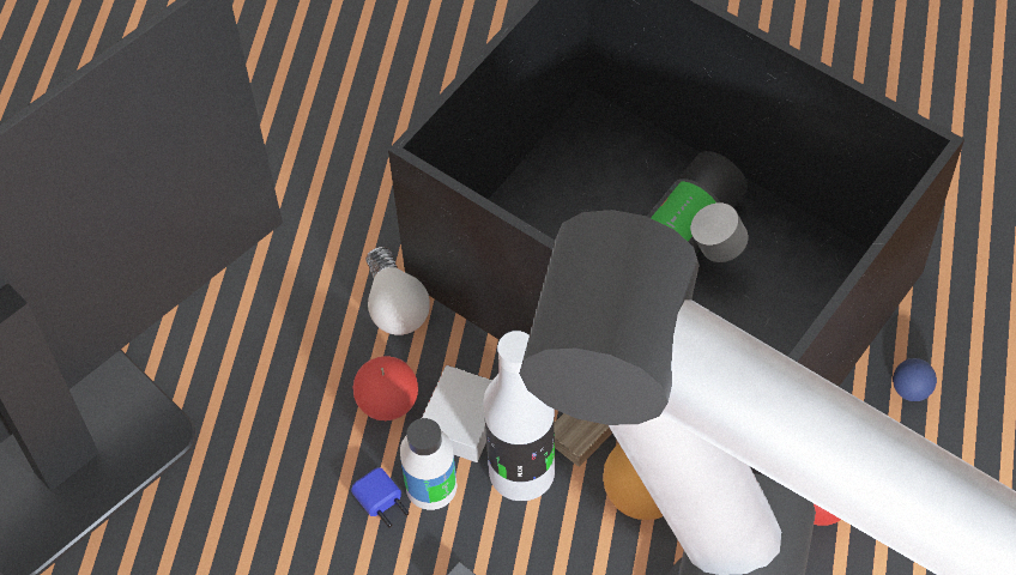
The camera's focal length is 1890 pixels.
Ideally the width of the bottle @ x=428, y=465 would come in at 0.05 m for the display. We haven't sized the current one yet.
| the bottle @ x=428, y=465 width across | 0.04 m. |
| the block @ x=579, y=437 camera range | 1.72 m. |
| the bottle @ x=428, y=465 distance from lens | 1.64 m. |
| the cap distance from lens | 1.75 m. |
